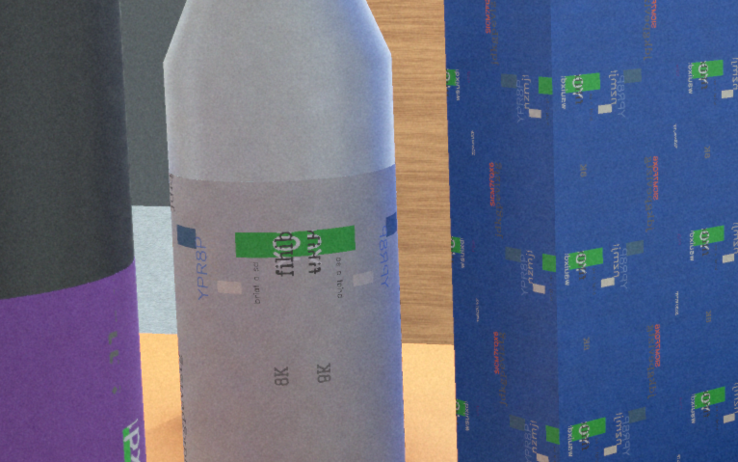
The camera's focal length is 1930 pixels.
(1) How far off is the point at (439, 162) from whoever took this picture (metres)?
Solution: 2.418 m.
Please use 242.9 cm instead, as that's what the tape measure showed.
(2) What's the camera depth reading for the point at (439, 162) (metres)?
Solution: 2.429 m.
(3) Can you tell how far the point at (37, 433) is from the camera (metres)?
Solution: 0.43 m.
